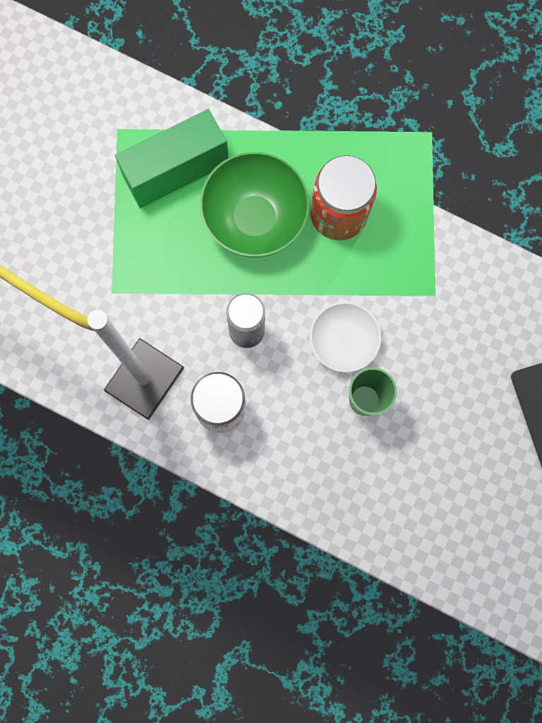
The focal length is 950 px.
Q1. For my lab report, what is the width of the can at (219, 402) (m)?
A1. 0.07

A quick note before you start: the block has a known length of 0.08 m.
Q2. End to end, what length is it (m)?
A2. 0.08

